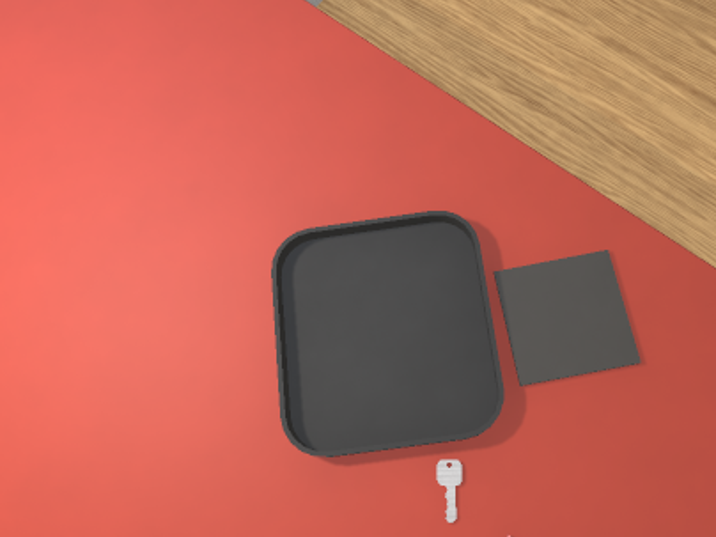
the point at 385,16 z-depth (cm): 141
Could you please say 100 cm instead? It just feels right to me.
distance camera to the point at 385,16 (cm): 141
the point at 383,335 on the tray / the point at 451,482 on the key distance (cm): 12
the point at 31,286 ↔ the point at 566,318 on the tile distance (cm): 46
